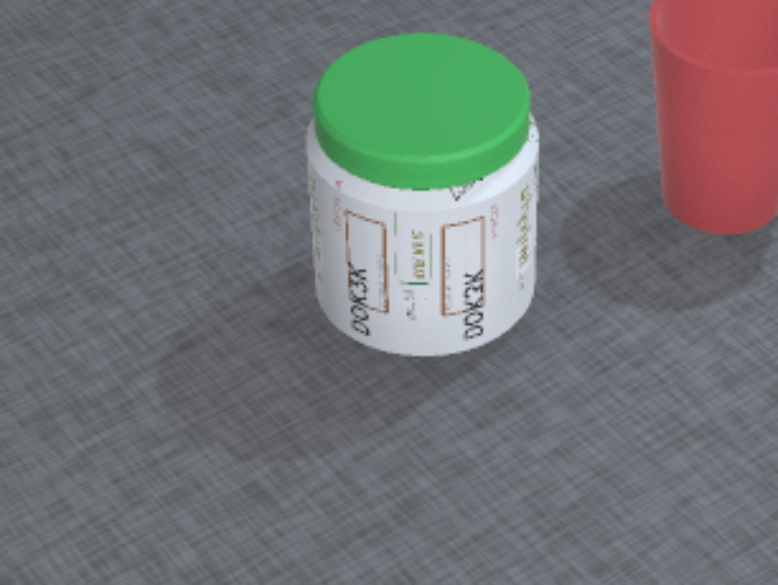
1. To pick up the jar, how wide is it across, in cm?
About 7.9 cm.
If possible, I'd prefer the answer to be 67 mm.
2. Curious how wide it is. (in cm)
Around 7.9 cm across.
